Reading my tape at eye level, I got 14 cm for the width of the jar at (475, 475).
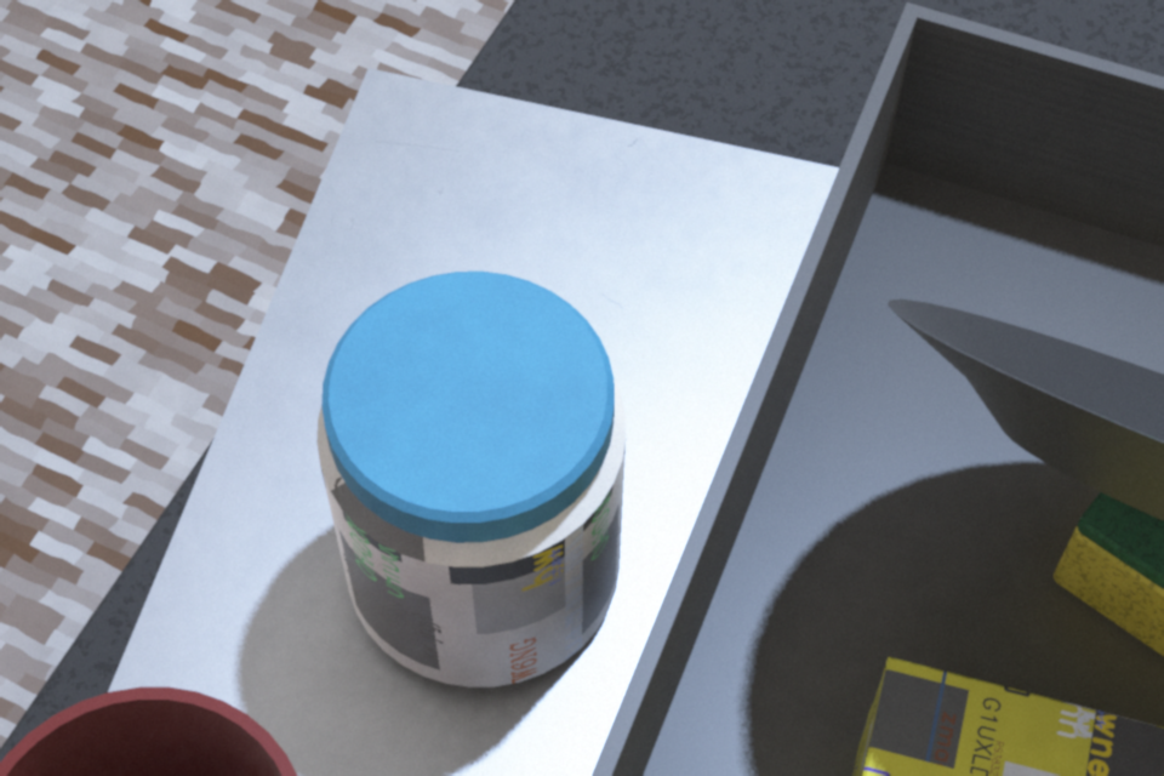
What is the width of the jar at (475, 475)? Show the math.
True size ≈ 14.0 cm (as stated)
Answer: 14.0 cm
